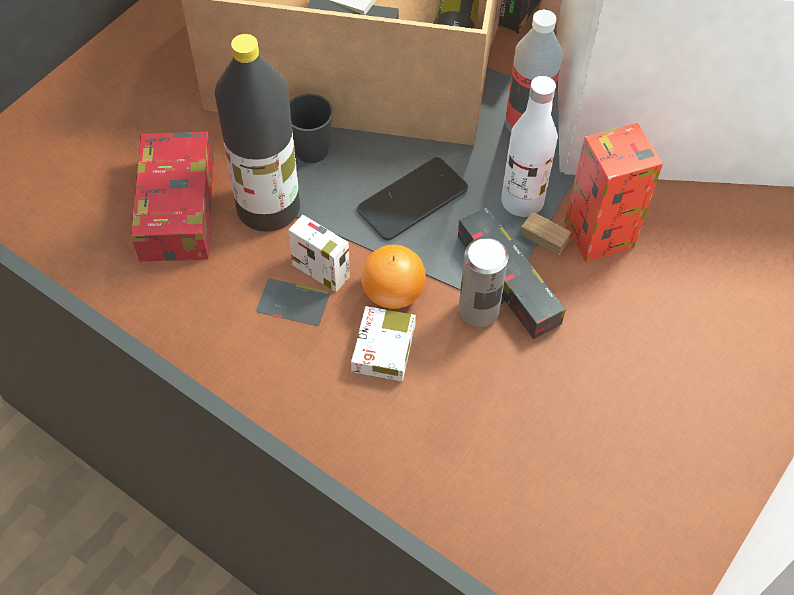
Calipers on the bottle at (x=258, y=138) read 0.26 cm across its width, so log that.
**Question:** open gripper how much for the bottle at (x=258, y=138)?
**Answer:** I think there's been a mix-up: it looks like 9 cm, not 0.26 cm.

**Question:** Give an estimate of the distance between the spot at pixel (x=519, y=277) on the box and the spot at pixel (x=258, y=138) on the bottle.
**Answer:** 38 cm

